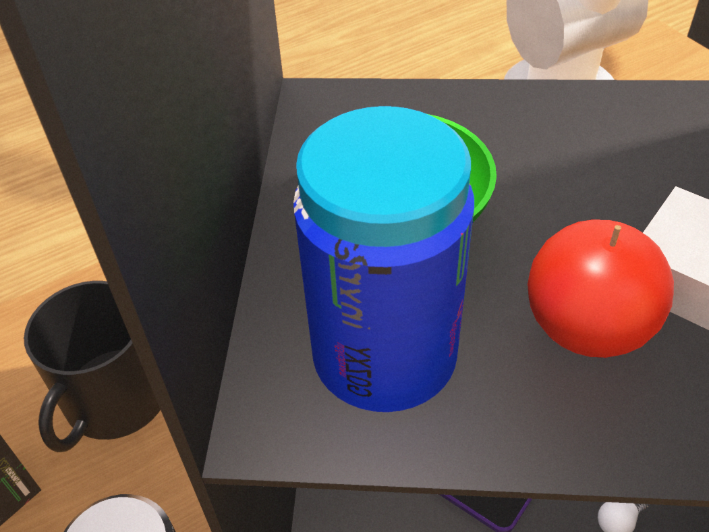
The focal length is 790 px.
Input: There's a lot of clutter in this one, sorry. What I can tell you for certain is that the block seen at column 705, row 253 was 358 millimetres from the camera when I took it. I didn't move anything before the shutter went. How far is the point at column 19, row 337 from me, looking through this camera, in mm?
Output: The camera is 728 millimetres from the point at column 19, row 337.
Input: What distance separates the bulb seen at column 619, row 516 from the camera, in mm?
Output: That's 566 millimetres.
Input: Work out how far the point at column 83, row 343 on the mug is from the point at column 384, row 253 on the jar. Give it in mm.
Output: I get 495 millimetres.
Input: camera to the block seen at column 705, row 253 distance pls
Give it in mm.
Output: You said it's 358 millimetres.
